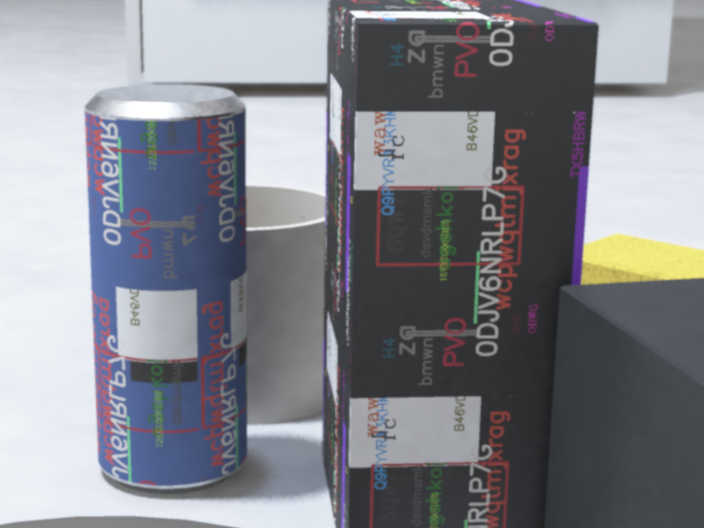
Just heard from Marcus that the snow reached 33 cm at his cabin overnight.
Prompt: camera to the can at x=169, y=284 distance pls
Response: 40.9 cm

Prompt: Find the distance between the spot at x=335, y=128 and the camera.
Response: 39.8 cm

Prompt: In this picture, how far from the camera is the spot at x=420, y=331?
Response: 35.1 cm

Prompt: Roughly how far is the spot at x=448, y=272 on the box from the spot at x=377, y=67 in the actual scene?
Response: 5.9 cm

